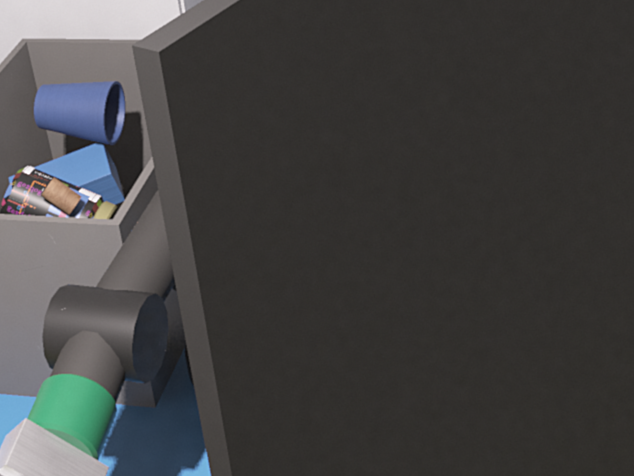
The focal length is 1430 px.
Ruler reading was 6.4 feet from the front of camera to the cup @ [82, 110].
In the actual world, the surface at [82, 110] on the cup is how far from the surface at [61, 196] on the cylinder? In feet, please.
0.6 feet
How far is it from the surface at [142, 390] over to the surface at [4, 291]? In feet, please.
0.7 feet
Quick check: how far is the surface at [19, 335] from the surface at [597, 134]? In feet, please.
2.5 feet
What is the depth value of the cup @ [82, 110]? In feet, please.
6.4 feet
